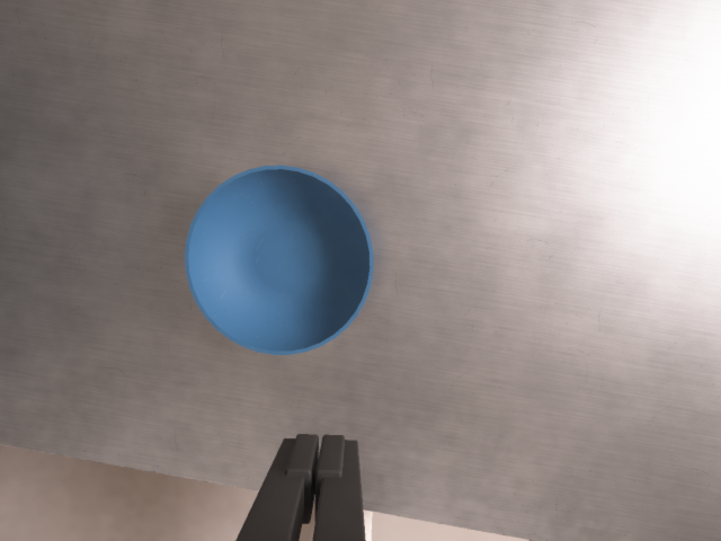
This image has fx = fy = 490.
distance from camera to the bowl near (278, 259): 16.6 inches.
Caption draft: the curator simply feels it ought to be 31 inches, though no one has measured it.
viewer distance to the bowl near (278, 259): 16.6 inches.
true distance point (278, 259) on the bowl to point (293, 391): 4.7 inches.
